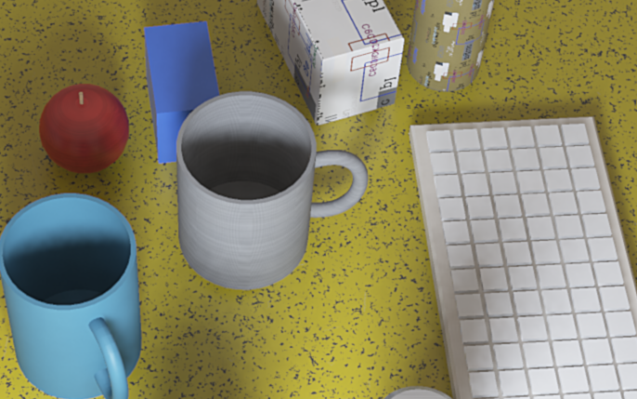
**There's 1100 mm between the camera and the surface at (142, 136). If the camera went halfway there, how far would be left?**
550 mm

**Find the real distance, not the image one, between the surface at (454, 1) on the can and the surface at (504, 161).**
Around 112 mm

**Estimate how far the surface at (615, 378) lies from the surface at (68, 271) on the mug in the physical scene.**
Around 338 mm

